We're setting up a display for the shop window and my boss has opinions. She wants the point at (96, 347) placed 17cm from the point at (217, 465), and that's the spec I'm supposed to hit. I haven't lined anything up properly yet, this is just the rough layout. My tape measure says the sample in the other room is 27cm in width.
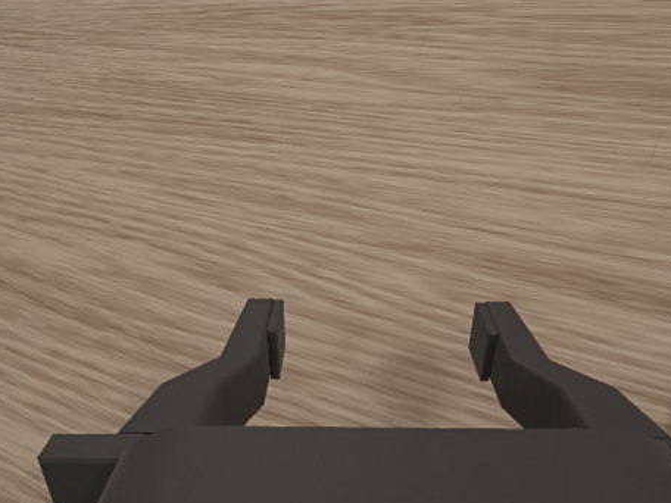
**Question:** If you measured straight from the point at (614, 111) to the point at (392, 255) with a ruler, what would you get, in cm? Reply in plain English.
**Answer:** Close to 11cm.

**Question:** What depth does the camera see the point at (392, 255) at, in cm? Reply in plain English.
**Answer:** The point at (392, 255) sits about 18cm away.

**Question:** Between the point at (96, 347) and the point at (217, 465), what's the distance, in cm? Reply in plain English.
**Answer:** Approximately 14cm.

